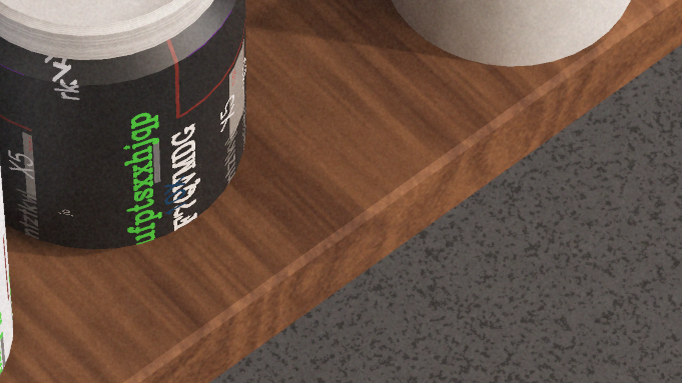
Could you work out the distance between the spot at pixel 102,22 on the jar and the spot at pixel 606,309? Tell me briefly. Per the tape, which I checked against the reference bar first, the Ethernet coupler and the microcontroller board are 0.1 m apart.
Around 0.83 m.
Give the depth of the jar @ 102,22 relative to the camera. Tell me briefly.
Somewhere near 1.29 m.
